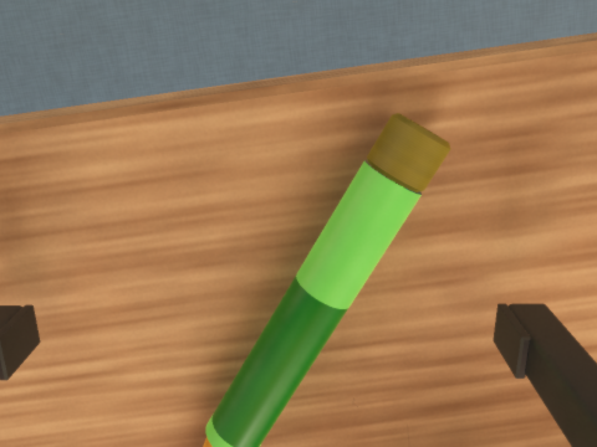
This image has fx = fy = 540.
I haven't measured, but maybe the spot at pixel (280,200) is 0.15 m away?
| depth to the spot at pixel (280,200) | 0.13 m |
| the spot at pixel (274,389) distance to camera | 0.13 m |
